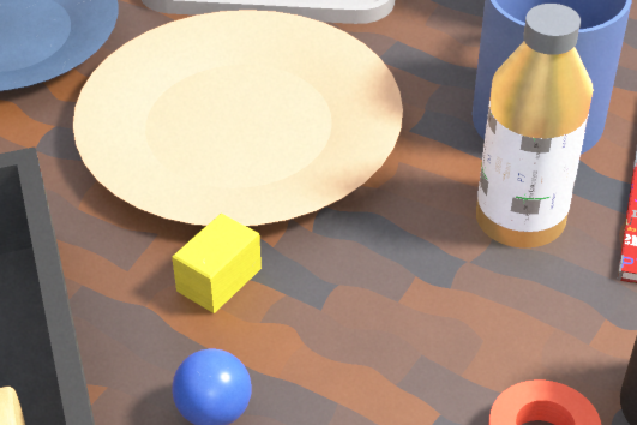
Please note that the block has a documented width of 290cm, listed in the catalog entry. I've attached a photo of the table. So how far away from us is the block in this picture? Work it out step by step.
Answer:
290cm can't be right, so I'll go by the picture.
Physical span ≈ 4.2 cm
Edge pixels: (195, 238), (240, 286)
Span in pixels = √((240 − 195)² + (286 − 238)²) = 66 px
Focal length ≈ 1260 px
Distance = focal length × physical span / span in pixels = 1260 × 4.2 / 66 = 80.2 cm
